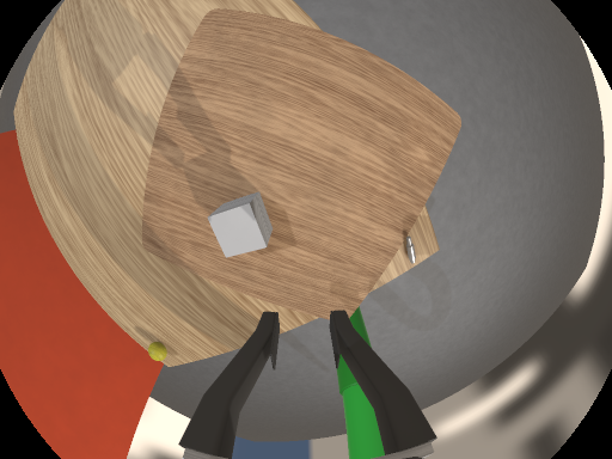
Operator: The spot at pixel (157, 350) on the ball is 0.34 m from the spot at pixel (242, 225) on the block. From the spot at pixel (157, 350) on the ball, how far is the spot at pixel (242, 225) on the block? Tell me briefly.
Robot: It comes to 0.34 m.
